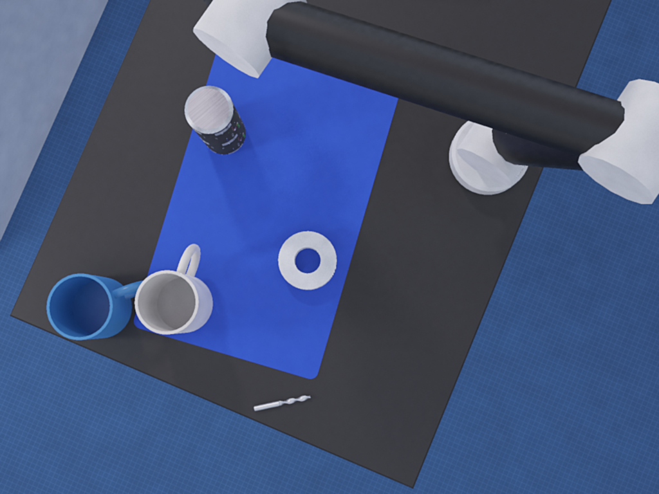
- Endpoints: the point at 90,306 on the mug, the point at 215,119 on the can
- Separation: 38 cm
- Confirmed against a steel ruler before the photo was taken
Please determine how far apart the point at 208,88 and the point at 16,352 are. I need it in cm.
133.3
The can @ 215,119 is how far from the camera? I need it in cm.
126.5
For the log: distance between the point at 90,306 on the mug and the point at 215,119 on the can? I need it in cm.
38
